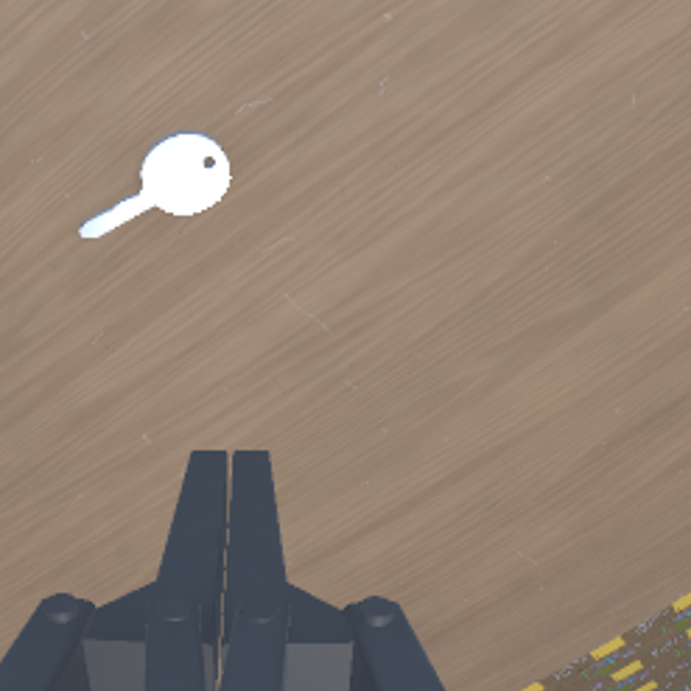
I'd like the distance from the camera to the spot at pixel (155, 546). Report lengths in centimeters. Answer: roughly 32.6 cm
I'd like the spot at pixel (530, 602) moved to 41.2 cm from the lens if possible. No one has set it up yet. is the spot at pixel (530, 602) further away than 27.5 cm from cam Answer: yep
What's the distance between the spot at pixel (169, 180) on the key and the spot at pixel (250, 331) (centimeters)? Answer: roughly 6.6 cm
